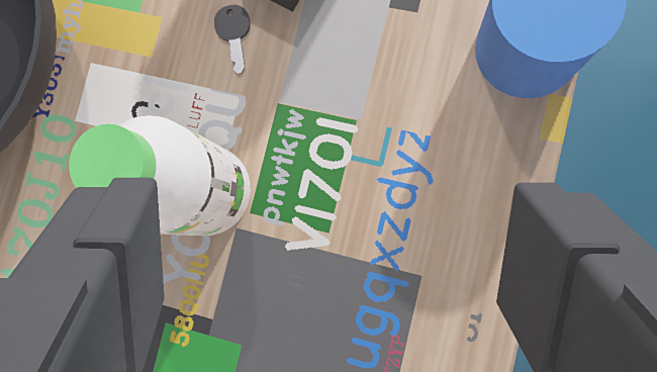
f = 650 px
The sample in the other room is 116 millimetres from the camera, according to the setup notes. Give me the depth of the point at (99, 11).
About 386 millimetres from the camera.
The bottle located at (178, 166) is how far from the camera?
Looks like 266 millimetres.
